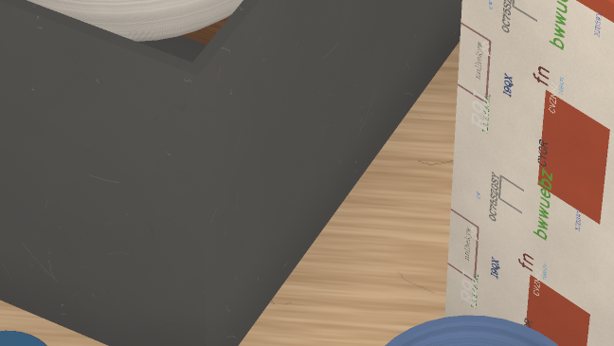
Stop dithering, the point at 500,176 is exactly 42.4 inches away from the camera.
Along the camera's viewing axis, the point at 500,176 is 42.4 inches out.
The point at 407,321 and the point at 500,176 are 4.6 inches apart.
